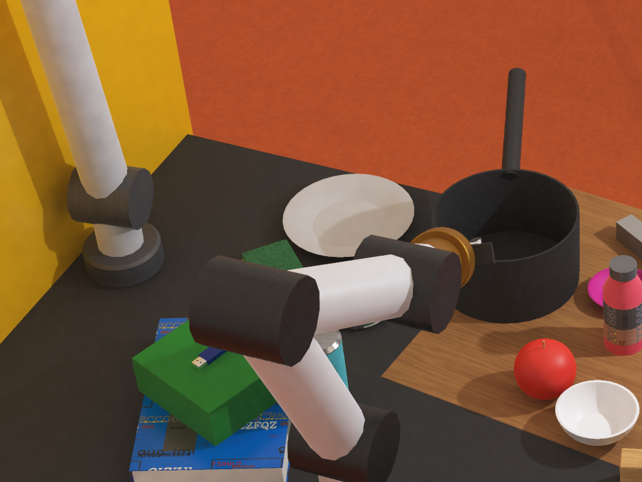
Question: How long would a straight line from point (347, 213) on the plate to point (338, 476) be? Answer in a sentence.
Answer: As the crow flies, point (347, 213) on the plate to point (338, 476) is 0.62 metres.

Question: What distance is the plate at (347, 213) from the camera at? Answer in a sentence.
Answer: Relative to the camera, the plate at (347, 213) sits at a depth of 2.49 metres.

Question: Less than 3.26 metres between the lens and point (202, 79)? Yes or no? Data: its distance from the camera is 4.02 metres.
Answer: no

